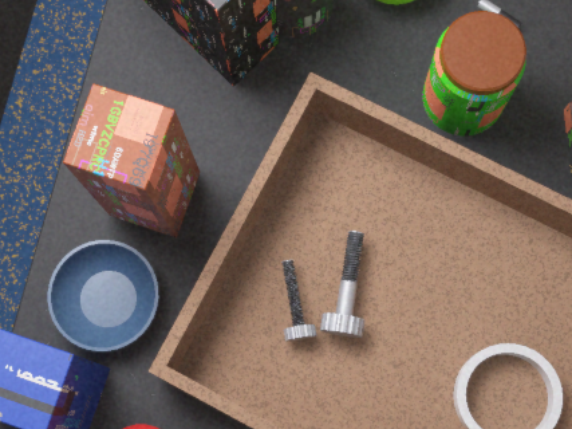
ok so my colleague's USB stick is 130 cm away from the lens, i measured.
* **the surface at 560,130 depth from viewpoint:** 109 cm.
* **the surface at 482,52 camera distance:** 96 cm.
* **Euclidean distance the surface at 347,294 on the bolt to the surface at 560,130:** 26 cm.
